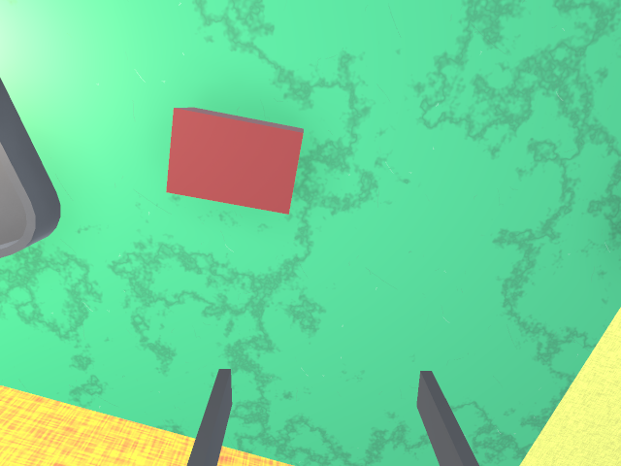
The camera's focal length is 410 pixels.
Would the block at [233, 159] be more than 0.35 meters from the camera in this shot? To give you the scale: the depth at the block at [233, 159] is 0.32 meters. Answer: No.
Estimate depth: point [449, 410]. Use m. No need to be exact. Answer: 0.18 meters.
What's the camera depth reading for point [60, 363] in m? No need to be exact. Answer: The camera is 0.44 meters from point [60, 363].
